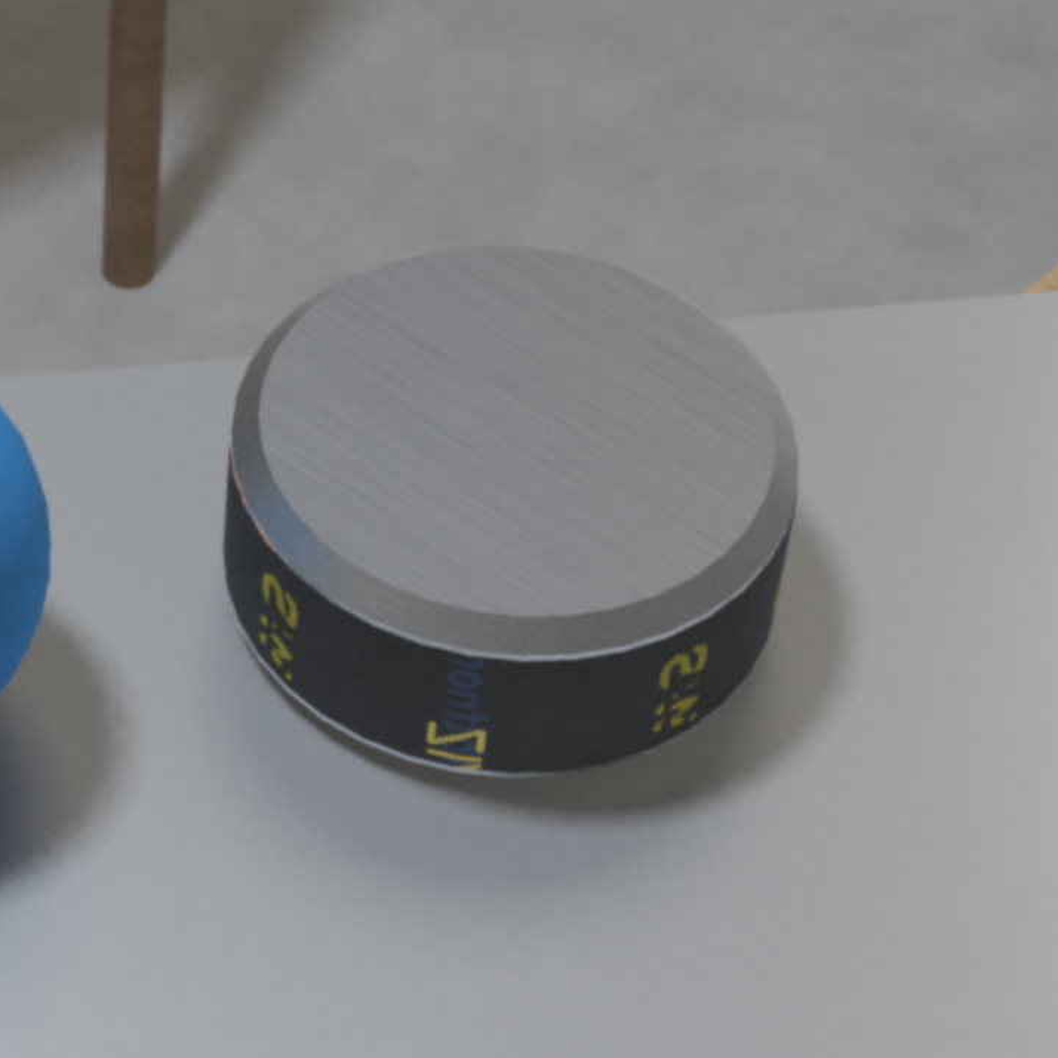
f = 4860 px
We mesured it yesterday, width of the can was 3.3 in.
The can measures 3.3 in across.
